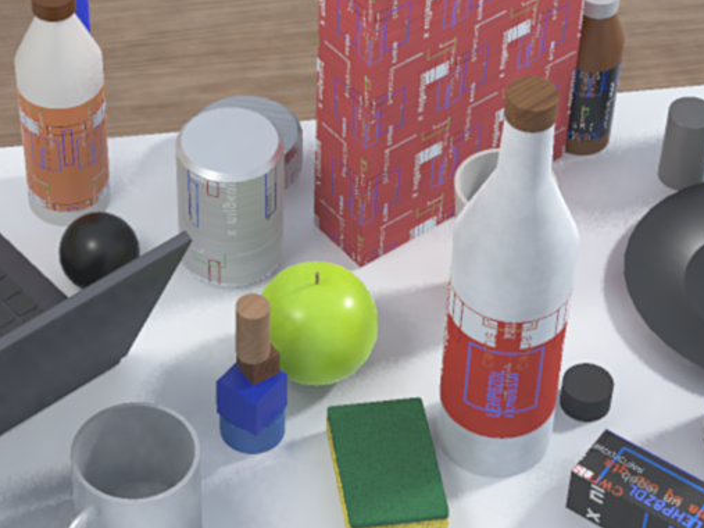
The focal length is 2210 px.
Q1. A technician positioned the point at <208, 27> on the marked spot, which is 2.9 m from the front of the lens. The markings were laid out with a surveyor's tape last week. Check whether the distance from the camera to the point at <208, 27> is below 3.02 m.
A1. yes

